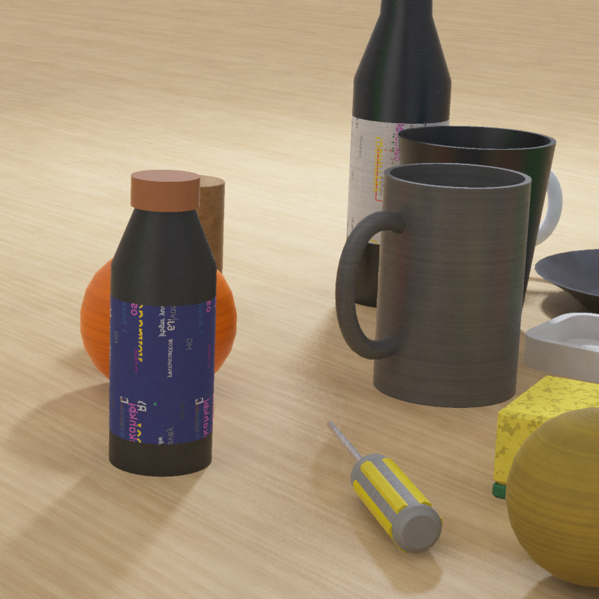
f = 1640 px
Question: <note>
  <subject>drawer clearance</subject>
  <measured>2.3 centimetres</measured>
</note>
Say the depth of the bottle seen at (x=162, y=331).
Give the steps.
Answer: Physical size ≈ 4.6 cm
Edge pixels: (109, 322), (215, 324)
Size in the image = √((215 − 109)² + (324 − 322)²) = 106 px
Depth = focal length × physical size ÷ size in the image = 1640 × 4.6 ÷ 106 = 71.2 cm
